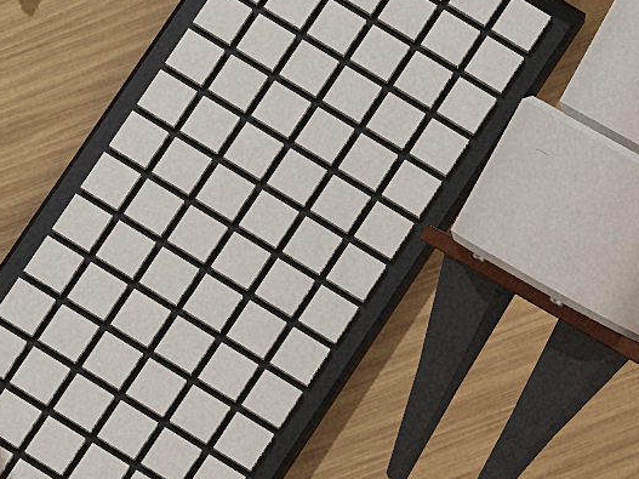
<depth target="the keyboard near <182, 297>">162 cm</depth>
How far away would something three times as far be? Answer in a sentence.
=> It works out to 486 cm.
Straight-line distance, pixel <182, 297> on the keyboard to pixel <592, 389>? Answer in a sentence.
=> It comes to 15 cm.
